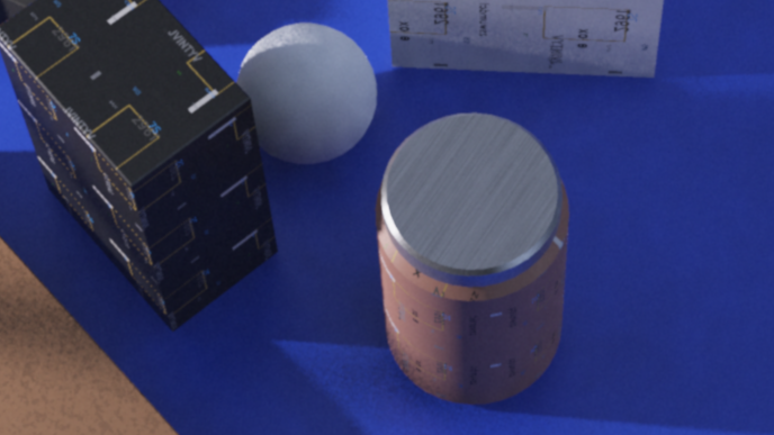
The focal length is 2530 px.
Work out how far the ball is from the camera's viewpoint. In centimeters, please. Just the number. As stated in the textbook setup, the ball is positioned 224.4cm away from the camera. 224.4
